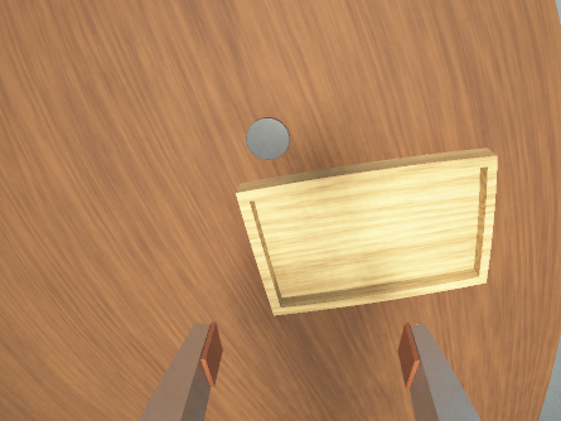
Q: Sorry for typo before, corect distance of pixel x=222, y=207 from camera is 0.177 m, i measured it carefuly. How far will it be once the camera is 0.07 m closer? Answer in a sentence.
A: It works out to 0.107 m.
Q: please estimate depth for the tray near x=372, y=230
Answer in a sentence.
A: Relative to the camera, the tray near x=372, y=230 sits at a depth of 0.172 m.
